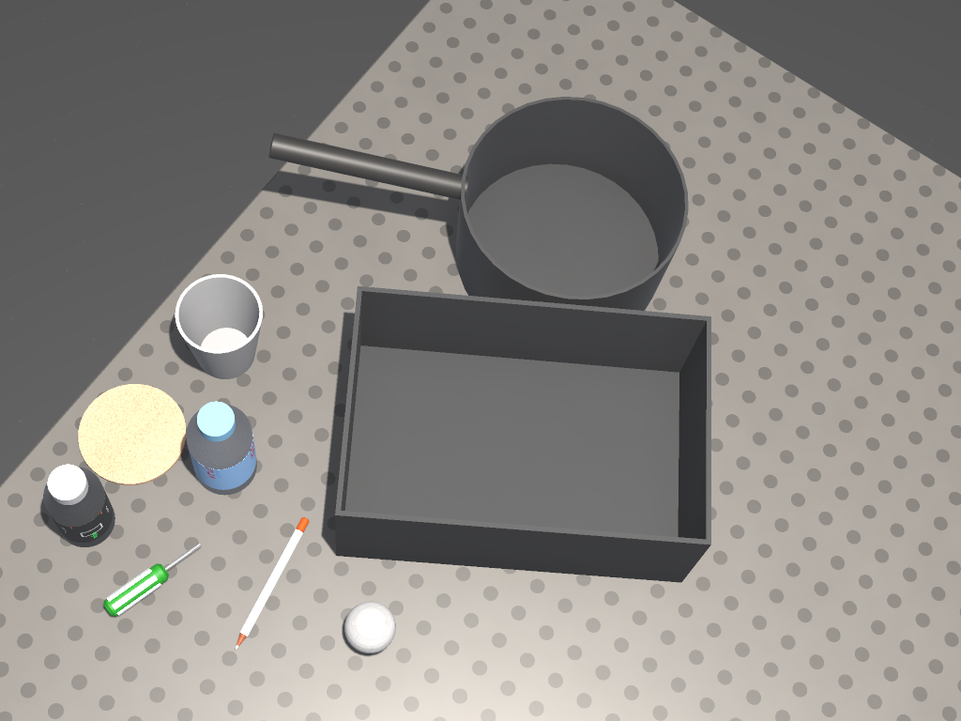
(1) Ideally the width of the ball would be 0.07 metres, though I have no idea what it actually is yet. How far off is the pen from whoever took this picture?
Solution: 1.33 metres
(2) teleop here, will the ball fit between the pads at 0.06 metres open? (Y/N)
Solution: Y
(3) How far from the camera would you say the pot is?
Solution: 1.49 metres
